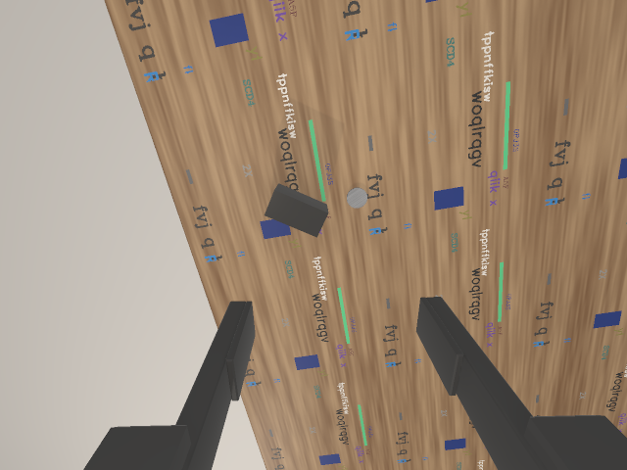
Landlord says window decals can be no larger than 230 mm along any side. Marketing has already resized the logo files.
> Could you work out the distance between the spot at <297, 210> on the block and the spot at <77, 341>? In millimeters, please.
About 1509 mm.
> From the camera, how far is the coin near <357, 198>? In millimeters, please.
About 260 mm.
